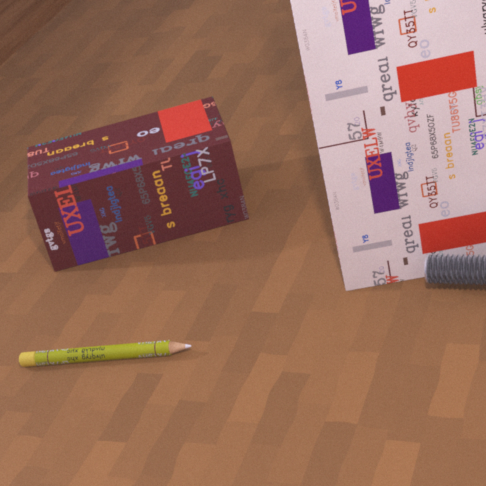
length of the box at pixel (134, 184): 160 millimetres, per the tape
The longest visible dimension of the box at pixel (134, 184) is 160 millimetres.
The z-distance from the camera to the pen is 727 millimetres.
